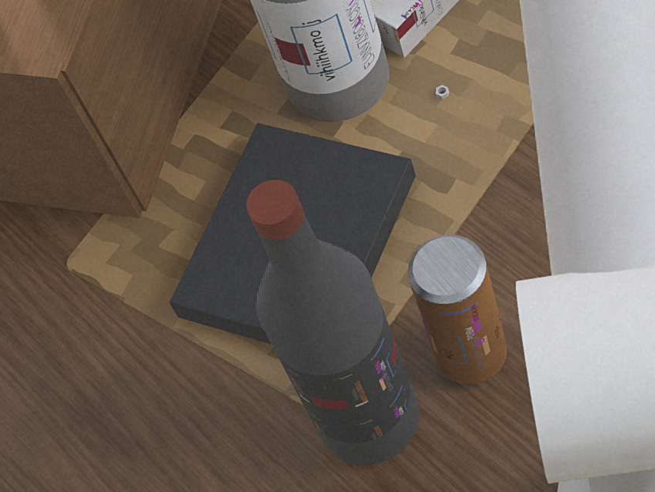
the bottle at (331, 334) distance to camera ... 98.4 cm
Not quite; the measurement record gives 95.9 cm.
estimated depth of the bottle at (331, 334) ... 95.9 cm
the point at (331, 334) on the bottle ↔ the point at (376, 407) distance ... 11 cm
